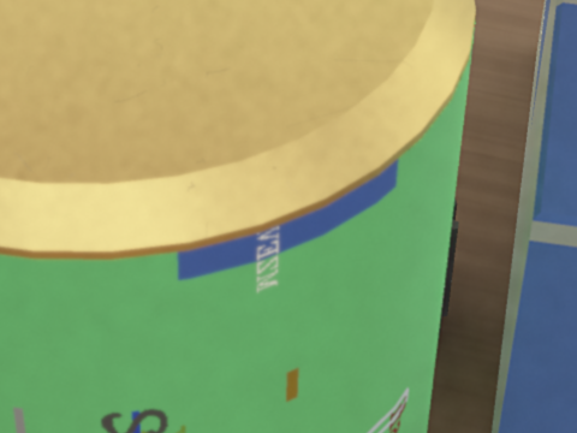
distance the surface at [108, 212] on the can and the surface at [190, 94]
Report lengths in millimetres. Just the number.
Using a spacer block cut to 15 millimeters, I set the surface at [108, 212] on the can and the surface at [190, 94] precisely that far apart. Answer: 15
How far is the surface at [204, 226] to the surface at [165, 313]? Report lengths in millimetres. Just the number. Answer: 10
